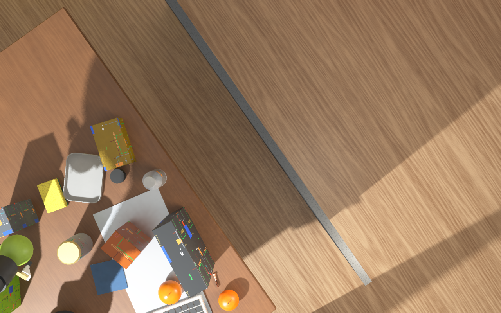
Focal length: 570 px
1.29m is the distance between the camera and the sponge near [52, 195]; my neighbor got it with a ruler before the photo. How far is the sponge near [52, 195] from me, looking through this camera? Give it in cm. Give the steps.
Distance ≈ 129.0 cm (from the question)
No estimate is needed, so the answer is 129.0 cm.
